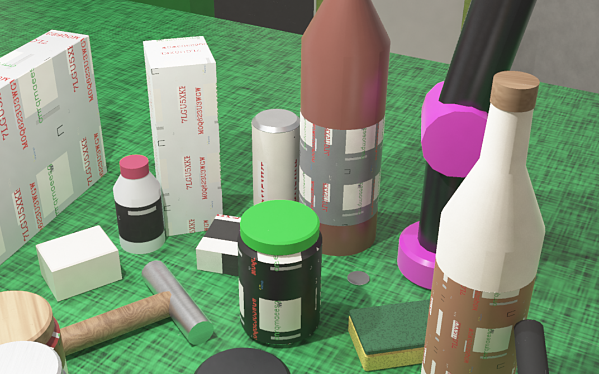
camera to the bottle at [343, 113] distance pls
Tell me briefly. About 30.4in from the camera.
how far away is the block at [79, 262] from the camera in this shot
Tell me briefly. About 30.8in from the camera.
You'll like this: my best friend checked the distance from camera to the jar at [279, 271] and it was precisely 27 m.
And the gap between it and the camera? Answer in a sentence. About 27.1in, going by the photo. Is 27 m a typo?
